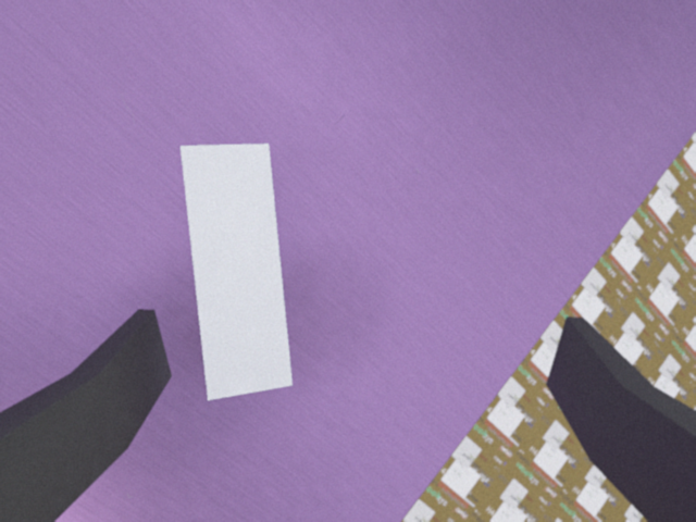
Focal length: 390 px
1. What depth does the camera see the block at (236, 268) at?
about 151 mm
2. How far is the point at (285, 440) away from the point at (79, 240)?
about 119 mm
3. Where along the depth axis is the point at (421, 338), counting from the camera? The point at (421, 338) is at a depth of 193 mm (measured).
193 mm
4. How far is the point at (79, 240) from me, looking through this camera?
about 155 mm
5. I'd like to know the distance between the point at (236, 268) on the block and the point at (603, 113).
about 213 mm
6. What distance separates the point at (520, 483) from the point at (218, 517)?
about 1436 mm
